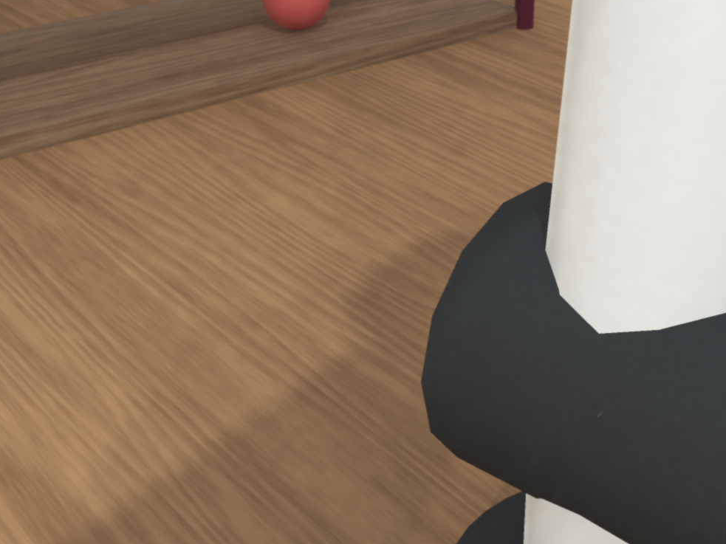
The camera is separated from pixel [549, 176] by 84.1 cm.
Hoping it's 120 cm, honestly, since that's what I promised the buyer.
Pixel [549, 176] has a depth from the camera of 84.1 cm.
